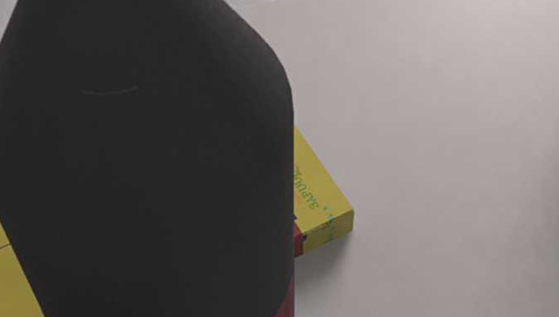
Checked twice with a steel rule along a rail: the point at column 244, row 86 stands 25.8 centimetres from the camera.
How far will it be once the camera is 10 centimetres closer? 15.8 centimetres
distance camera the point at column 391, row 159 about 57.4 centimetres
